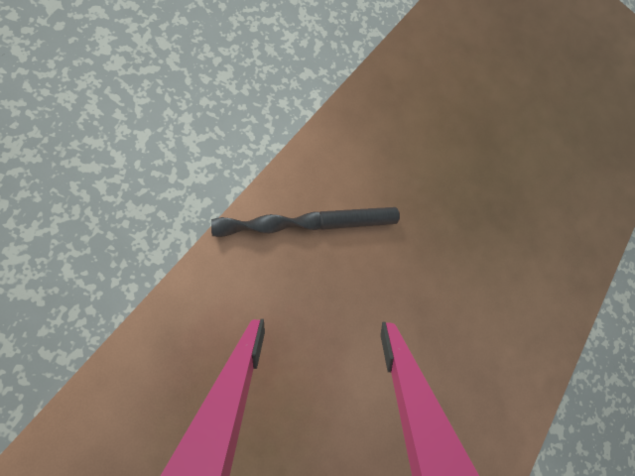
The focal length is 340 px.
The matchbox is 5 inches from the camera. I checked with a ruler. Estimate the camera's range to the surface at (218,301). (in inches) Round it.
7 inches
